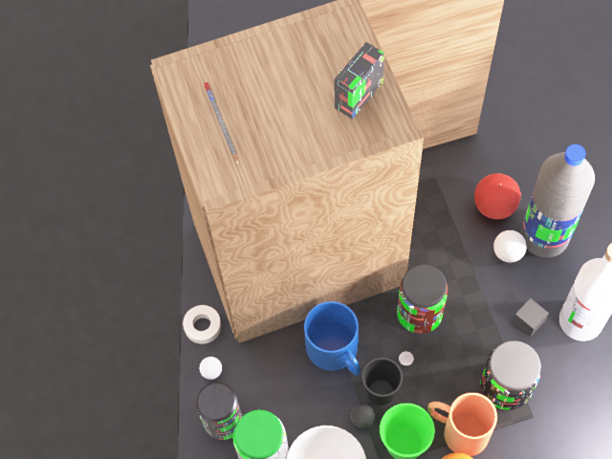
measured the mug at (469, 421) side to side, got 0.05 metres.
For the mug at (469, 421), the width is 0.05 metres.
